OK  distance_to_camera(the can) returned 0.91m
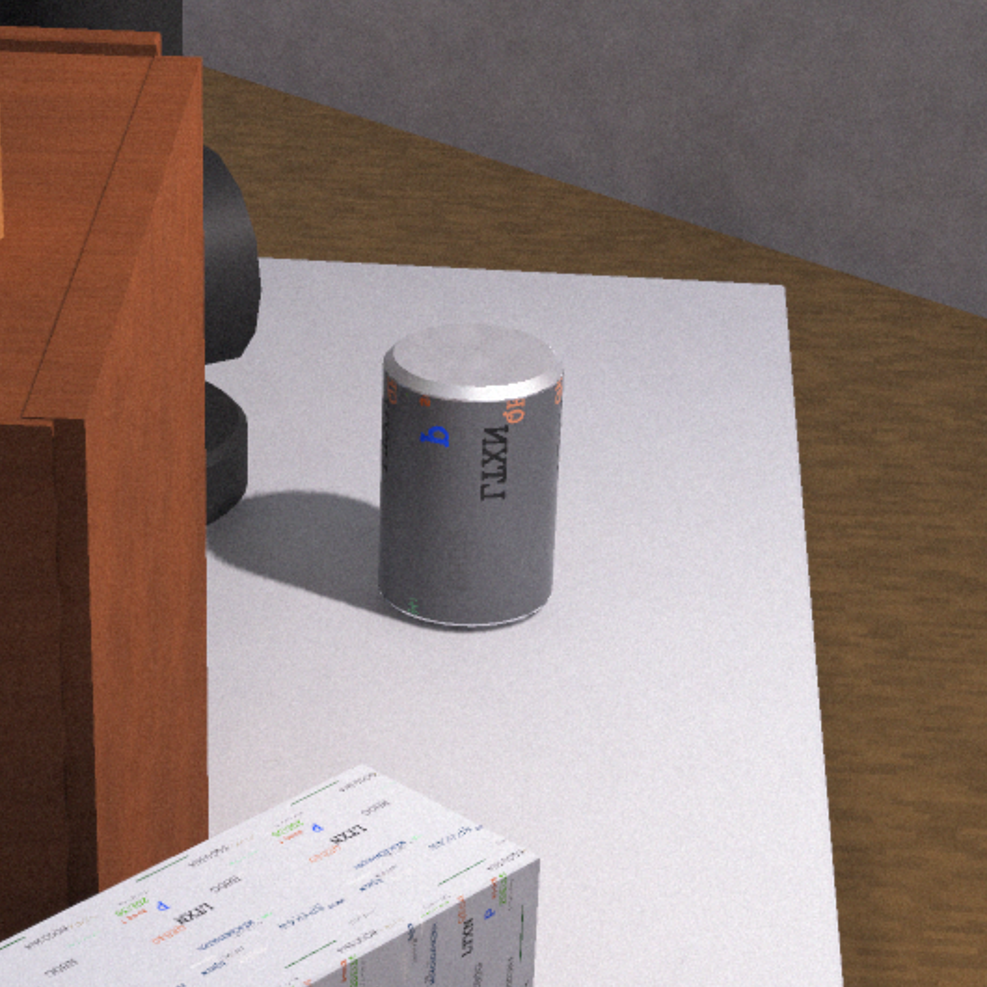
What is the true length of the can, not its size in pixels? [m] 0.09m
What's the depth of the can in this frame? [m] 0.91m
